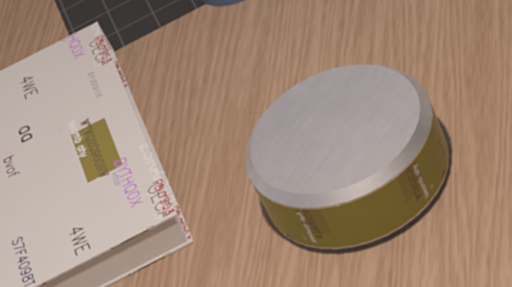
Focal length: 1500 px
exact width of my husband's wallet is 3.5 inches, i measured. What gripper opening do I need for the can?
3.2 inches
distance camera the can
24.7 inches
